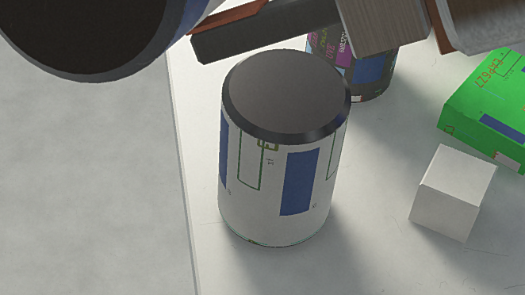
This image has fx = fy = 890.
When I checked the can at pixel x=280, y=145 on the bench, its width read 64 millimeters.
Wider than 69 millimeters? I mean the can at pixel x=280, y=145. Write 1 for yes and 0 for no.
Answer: 0
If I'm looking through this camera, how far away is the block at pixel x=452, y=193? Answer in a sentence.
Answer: That's 499 millimeters.
